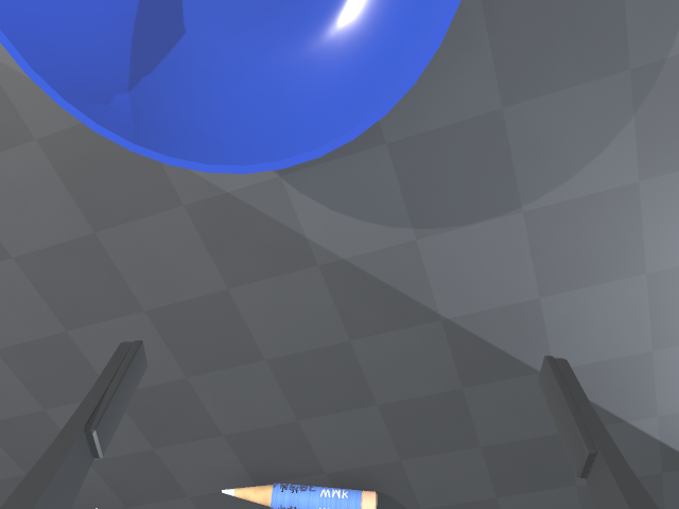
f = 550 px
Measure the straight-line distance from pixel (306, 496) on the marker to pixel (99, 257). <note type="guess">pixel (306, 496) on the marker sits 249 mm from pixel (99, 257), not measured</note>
In the real scene, pixel (306, 496) on the marker and pixel (99, 257) are separated by 182 mm, point to point.
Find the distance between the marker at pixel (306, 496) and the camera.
Seen from the camera, the marker at pixel (306, 496) lies at a depth of 322 mm.
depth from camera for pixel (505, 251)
Pixel (505, 251) sits 241 mm from the camera.
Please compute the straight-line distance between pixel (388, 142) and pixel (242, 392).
A straight line from pixel (388, 142) to pixel (242, 392) would be 160 mm long.
